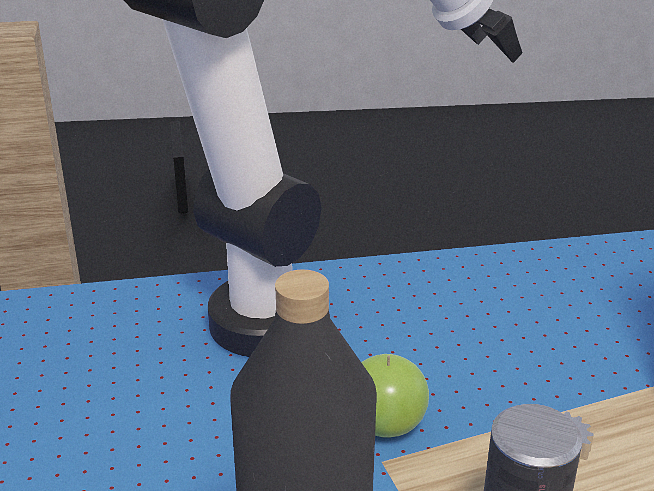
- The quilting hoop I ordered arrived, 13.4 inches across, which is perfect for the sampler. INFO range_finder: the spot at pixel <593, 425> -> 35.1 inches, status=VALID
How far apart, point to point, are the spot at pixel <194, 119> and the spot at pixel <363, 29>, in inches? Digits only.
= 109.5
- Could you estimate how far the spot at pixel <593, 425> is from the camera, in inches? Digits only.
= 35.1
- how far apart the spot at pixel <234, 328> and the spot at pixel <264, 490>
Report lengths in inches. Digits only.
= 15.8
